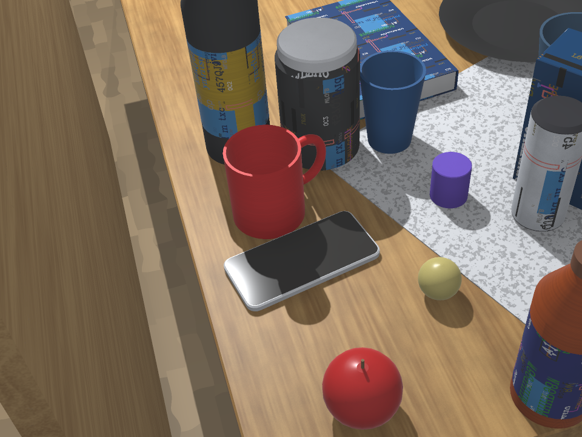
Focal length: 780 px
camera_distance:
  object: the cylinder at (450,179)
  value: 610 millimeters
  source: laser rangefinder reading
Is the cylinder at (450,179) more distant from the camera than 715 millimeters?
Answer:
No.
